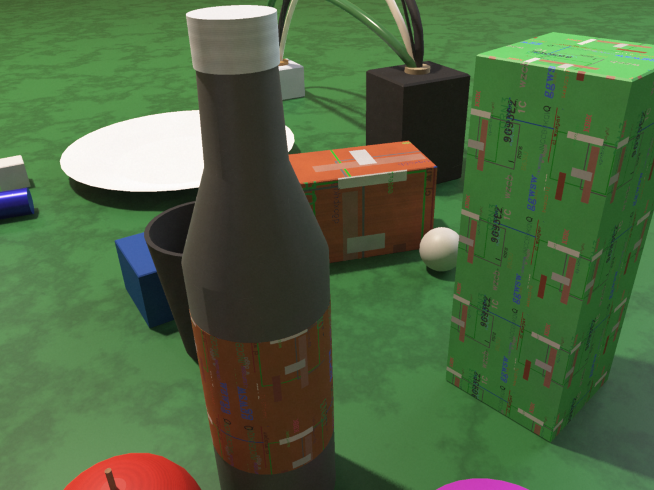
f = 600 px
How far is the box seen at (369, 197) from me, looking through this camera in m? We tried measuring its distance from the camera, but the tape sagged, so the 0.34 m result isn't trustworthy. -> 0.478 m
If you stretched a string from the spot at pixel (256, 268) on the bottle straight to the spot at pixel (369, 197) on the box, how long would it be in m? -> 0.271 m
